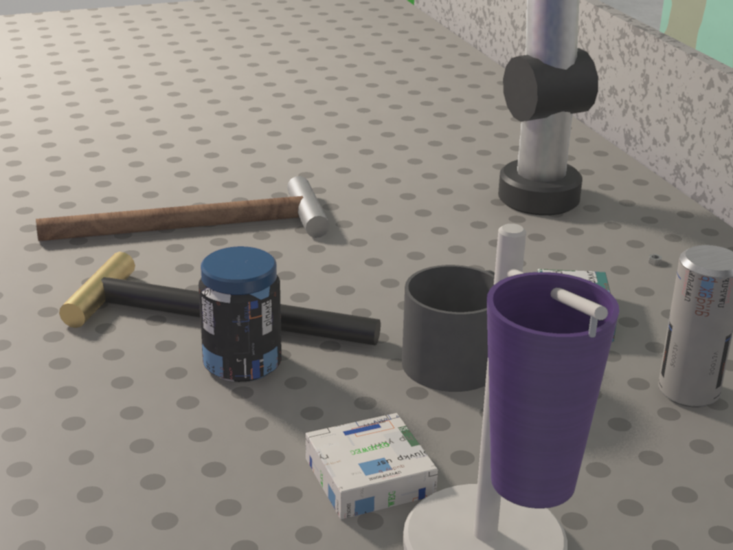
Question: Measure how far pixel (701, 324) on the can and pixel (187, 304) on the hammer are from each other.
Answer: 47 cm

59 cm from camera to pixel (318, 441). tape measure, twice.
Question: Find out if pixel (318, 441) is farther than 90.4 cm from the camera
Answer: nope

